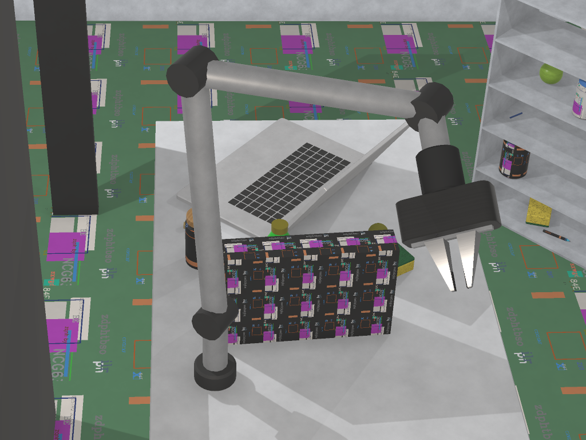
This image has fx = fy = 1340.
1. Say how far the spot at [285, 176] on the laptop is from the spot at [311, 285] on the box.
~0.48 m
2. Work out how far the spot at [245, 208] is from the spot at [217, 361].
~0.47 m
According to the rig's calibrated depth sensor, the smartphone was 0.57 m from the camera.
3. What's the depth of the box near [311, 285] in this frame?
~2.28 m
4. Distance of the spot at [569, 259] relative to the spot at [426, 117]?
~2.13 m
